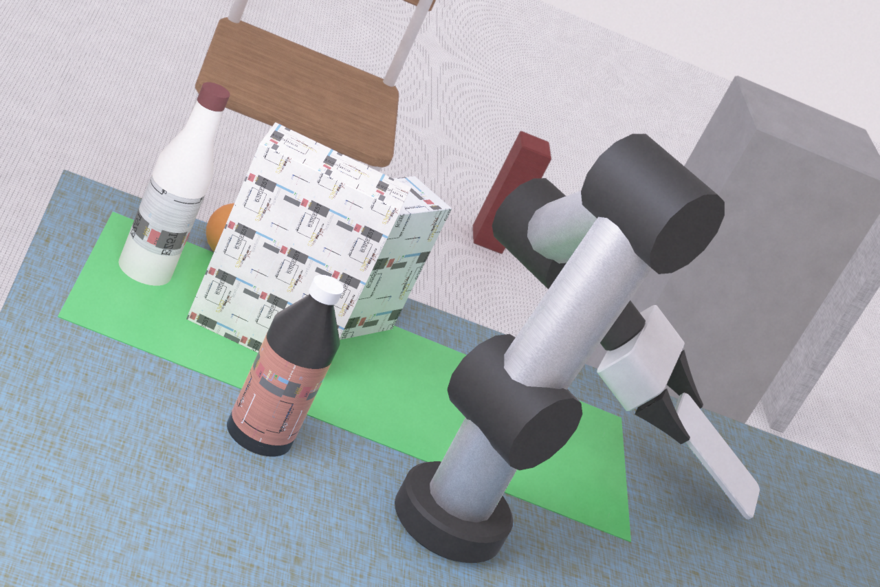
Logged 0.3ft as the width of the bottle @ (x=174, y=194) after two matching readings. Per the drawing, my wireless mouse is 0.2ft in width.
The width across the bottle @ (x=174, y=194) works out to 0.3ft.
